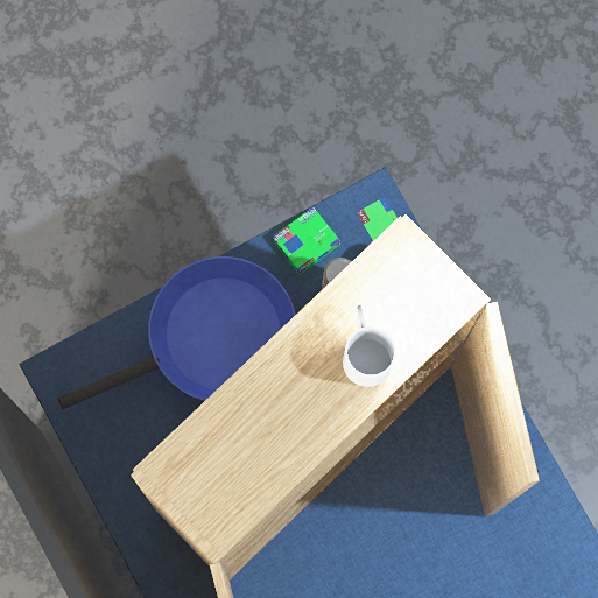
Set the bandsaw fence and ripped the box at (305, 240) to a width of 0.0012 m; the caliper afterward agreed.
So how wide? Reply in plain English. Roughly 0.08 m. The 0.0012 m figure must have the wrong number or unit.
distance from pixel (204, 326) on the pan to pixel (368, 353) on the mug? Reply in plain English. Straight line: 0.62 m.
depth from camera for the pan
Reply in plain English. Around 3.16 m.
